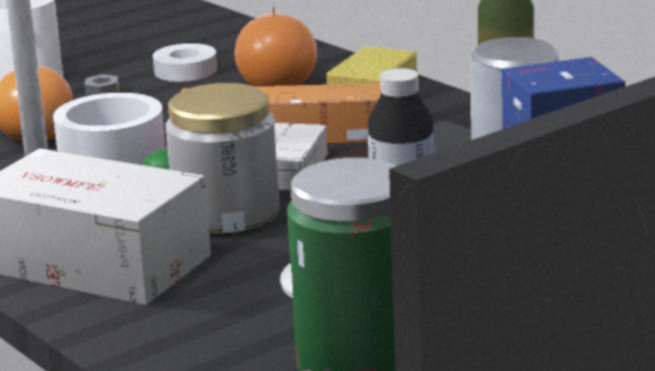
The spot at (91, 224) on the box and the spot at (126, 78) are 0.5m apart.
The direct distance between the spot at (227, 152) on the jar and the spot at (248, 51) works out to 0.3m.
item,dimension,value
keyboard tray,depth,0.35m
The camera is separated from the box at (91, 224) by 1.2m.
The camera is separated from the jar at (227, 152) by 1.3m.
